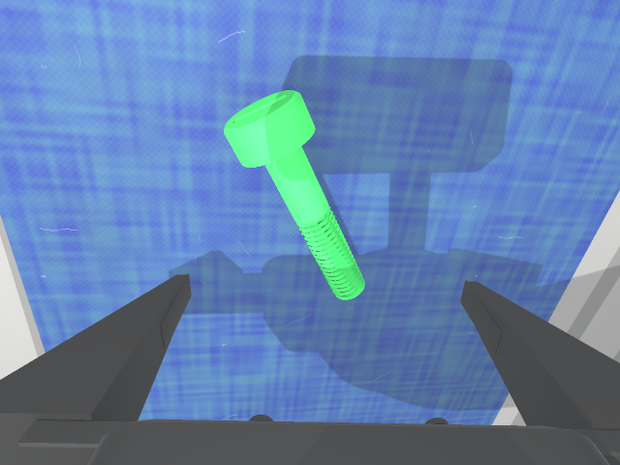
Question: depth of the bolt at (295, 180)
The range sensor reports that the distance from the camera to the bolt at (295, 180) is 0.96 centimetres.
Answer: Roughly 14 centimetres. The 0.96 centimetres figure must have the wrong number or unit.

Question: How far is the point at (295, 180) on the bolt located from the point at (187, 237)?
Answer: 6 centimetres.

